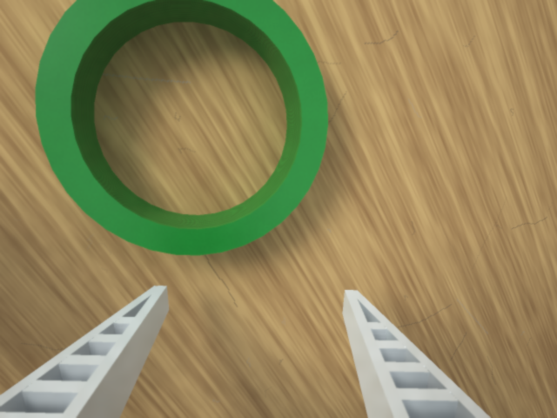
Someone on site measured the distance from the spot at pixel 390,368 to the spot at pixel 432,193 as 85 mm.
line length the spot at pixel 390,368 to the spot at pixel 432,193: 85 mm.
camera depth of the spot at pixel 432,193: 135 mm.
